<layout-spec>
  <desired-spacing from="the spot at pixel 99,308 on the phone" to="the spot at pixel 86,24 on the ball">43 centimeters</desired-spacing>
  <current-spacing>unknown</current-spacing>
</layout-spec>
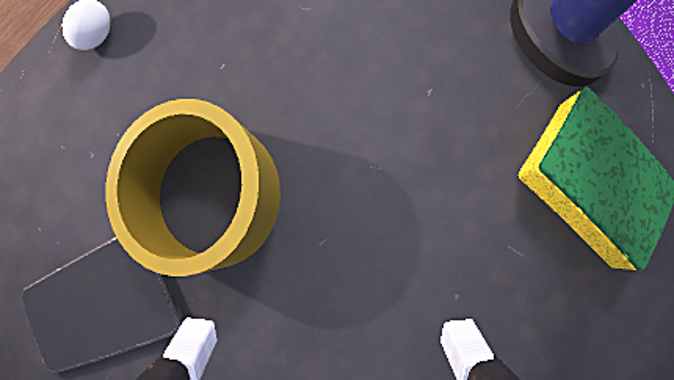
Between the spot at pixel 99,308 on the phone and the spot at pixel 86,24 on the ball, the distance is 21 centimeters.
